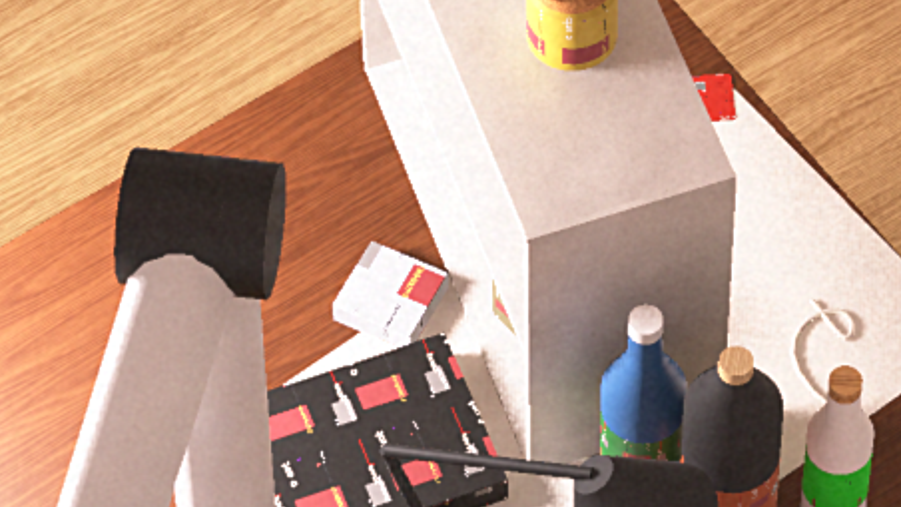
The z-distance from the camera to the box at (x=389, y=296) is 4.47 m.
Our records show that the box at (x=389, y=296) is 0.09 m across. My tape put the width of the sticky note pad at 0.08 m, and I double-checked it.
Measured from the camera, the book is 4.55 m away.
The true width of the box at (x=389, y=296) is 0.09 m.
